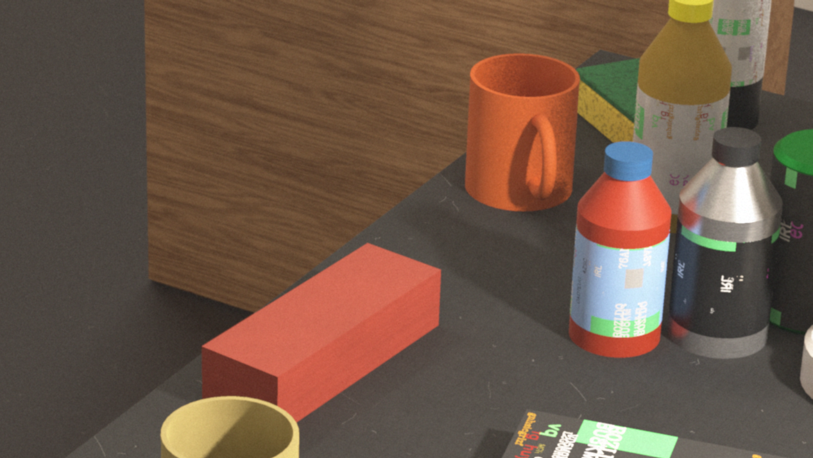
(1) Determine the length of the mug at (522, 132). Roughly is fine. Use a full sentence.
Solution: The longest visible dimension of the mug at (522, 132) is 12 centimeters.
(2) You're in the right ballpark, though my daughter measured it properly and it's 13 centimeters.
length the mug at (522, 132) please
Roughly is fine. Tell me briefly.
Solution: Along its longest axis, the mug at (522, 132) measures 13 centimeters.
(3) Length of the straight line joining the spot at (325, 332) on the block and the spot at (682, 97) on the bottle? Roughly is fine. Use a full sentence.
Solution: Going straight from the spot at (325, 332) on the block to the spot at (682, 97) on the bottle covers 37 centimeters.
